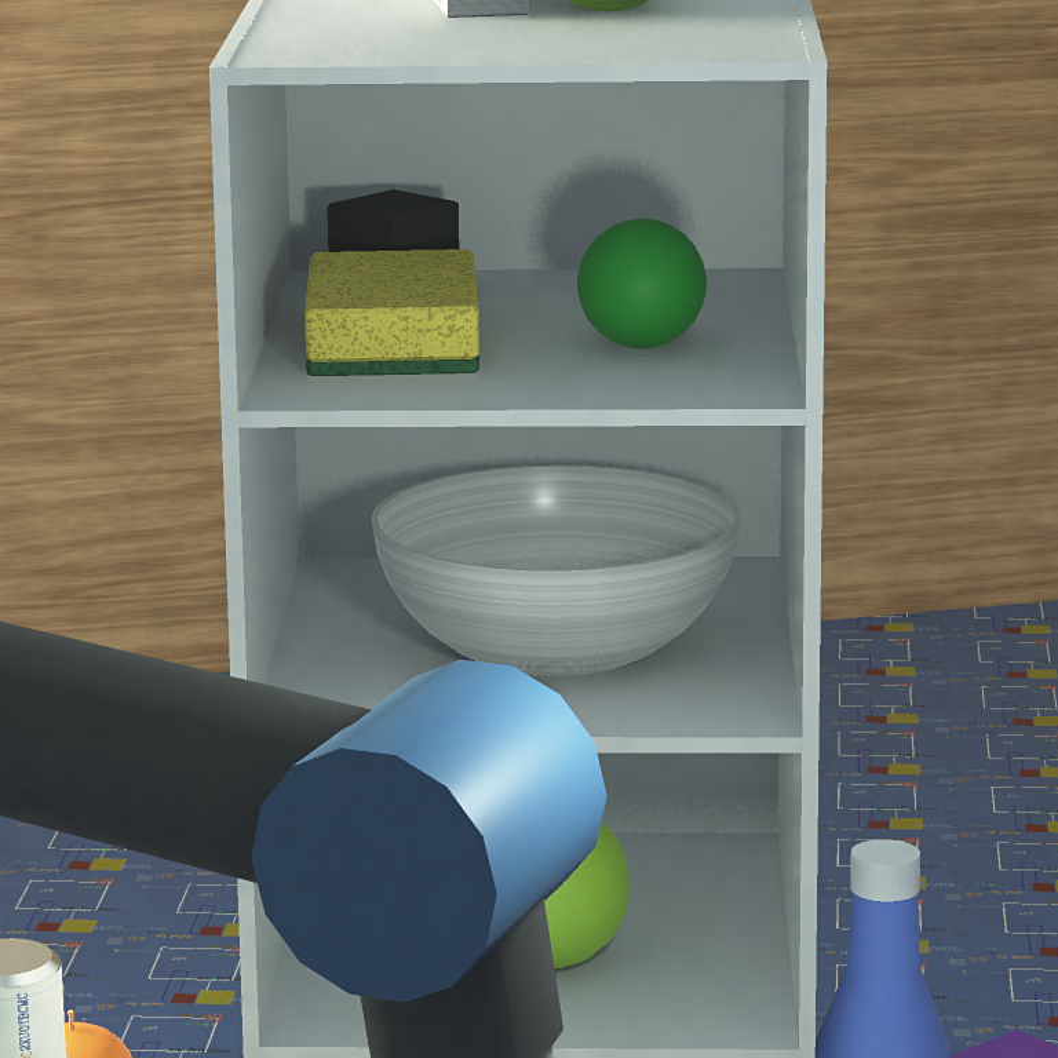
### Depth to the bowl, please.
Approx. 181 centimeters

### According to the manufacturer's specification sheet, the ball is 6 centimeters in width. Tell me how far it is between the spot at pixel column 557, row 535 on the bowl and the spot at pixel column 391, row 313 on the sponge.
Approx. 22 centimeters

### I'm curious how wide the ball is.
6 centimeters

